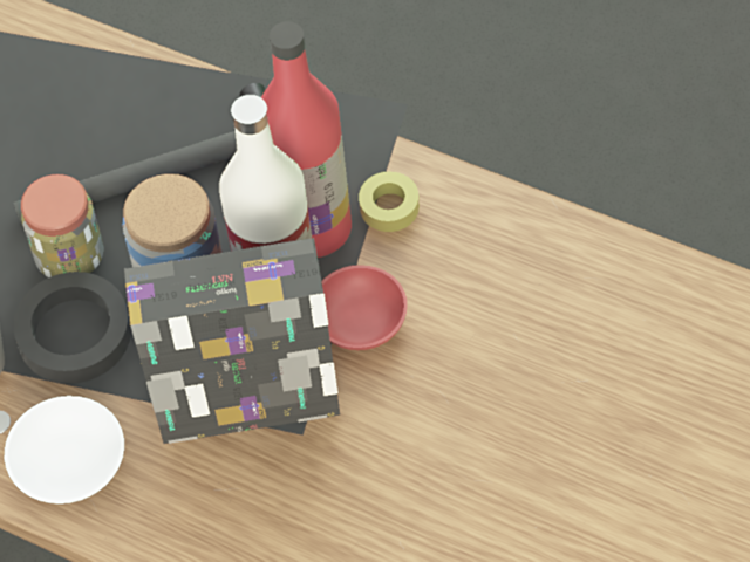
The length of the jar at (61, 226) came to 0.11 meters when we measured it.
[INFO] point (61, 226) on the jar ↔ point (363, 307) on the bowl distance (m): 0.34
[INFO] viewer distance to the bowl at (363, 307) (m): 2.6
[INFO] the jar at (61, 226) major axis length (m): 0.11
